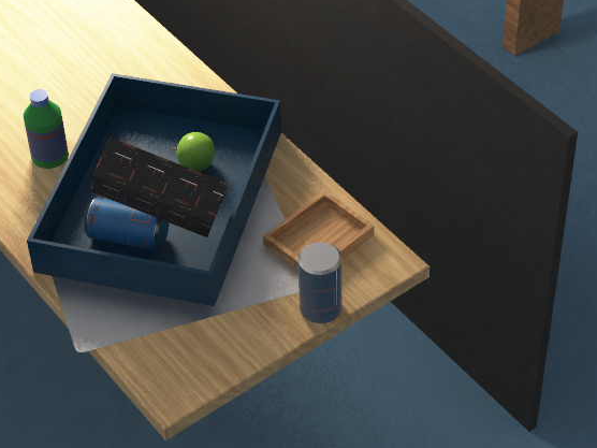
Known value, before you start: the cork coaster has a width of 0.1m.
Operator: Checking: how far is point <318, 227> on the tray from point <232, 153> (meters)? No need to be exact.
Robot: 0.2m
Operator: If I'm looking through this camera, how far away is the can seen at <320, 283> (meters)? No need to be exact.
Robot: 2.4m
